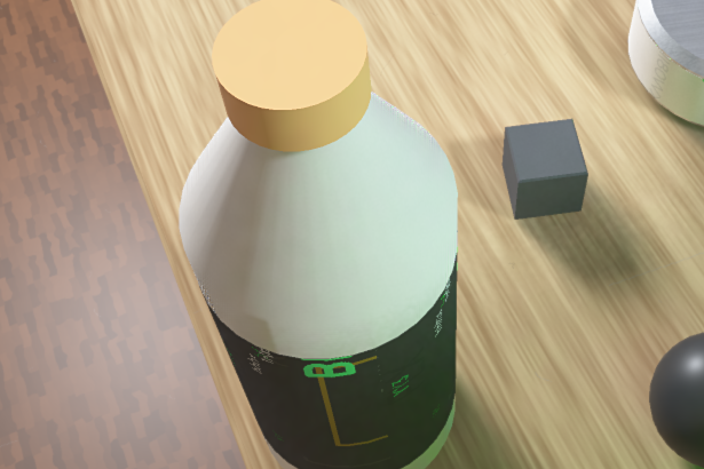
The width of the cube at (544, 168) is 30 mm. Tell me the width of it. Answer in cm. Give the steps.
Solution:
True size: about 3.0 cm (your figure)
So the width is 3.0 cm.
